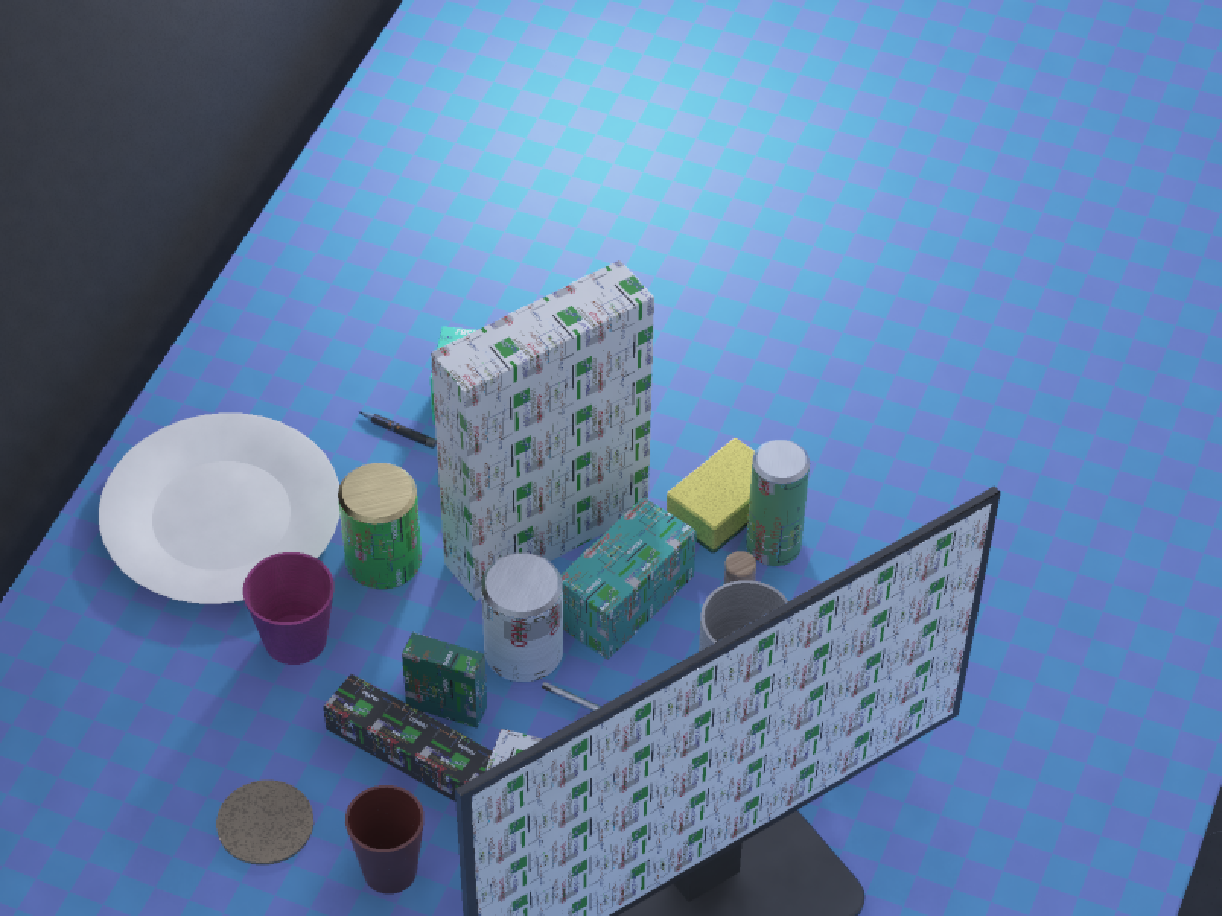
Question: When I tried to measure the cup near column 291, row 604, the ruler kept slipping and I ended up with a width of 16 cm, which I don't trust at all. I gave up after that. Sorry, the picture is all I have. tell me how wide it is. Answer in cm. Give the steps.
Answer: Distance from the camera ≈ 263.9 cm
Edges: (248, 608), (330, 608)
Size in pixels = 330 - 248 = 82 px
Focal length ≈ 2800 px
Actual size = distance from the camera · size in pixels / focal length = 263.9 · 82 / 2800 = 7.7 cm
